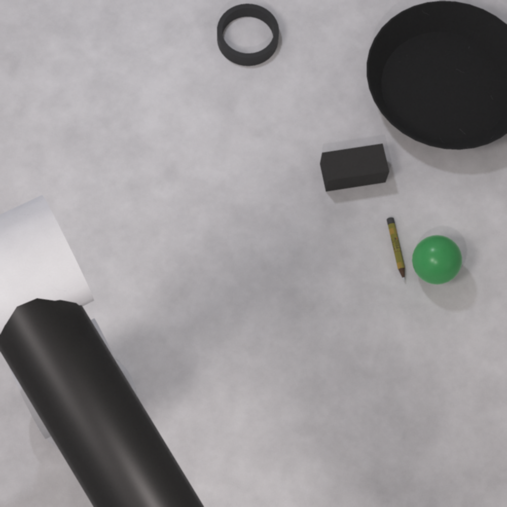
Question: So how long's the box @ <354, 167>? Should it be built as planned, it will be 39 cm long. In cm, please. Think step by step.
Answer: Distance ~ 148.2 cm
Endpoints: (321, 172), (386, 162)
Apparent span = sqrt((386 - 321)**2 + (172 - 162)**2) = 66 px
Focal length ~ 1070 px
Real span = distance * apparent span / focal length = 148.2 * 66 / 1070 = 9.1 cm
